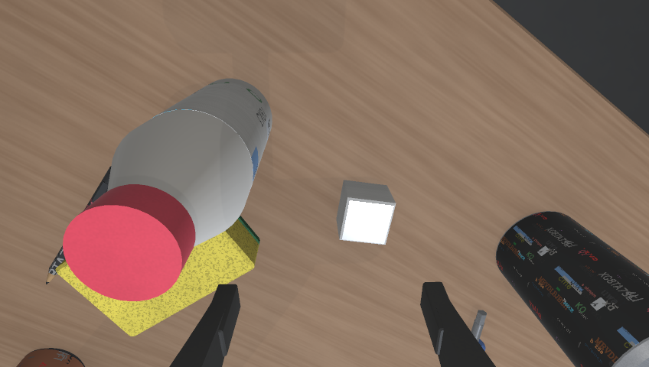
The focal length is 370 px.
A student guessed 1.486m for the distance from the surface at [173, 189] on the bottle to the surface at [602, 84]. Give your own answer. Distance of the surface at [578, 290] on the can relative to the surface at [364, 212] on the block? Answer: Approximately 0.129m.
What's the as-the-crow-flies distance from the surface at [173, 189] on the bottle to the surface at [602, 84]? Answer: Approximately 1.227m.
